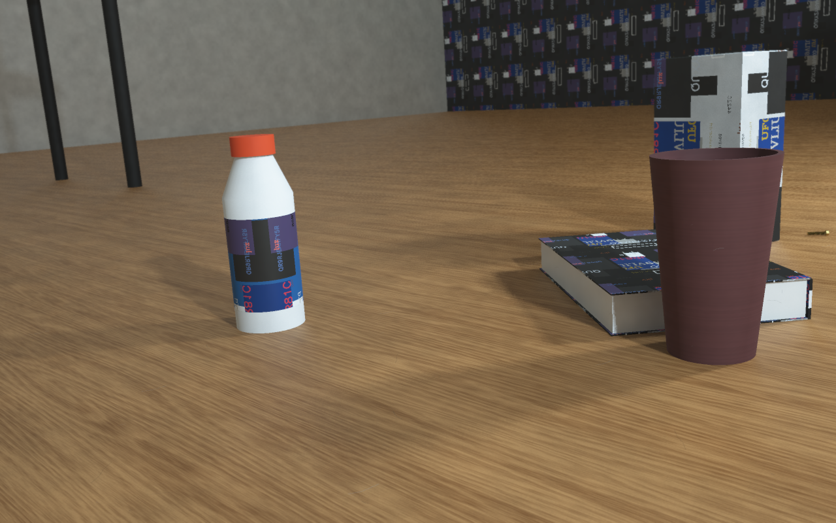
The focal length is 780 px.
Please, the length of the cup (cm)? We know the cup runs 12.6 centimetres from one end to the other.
The true length of the cup, not its pixel size, is 12.6 cm.
